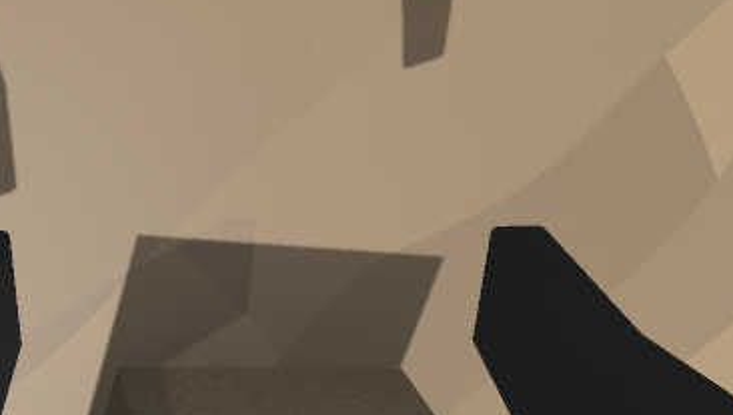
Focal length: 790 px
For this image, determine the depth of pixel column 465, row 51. That's 16.6 centimetres.
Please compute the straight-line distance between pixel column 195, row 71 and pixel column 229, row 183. I get 2.6 centimetres.
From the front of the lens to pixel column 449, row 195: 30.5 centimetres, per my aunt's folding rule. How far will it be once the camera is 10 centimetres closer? It works out to 20.5 centimetres.
